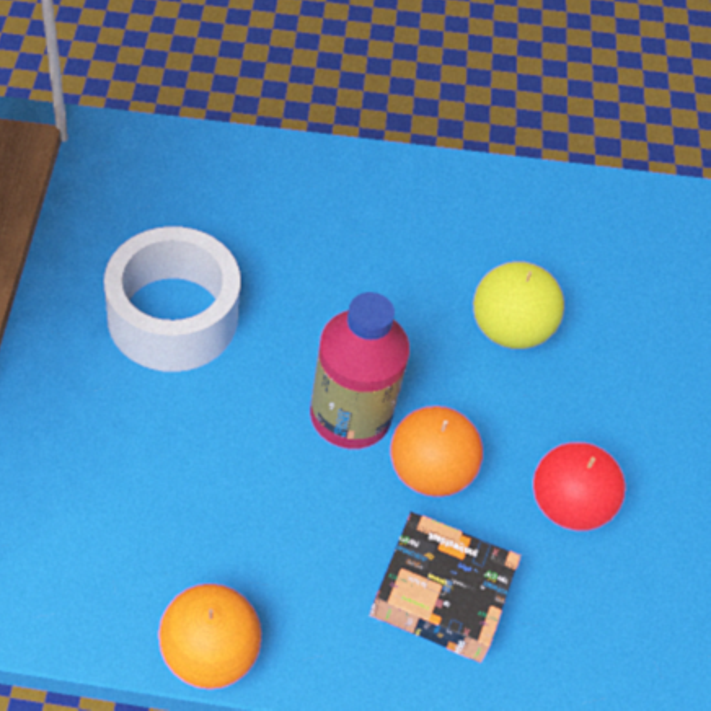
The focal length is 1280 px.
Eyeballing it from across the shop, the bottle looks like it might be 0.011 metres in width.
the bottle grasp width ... 0.059 metres
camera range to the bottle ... 0.85 metres
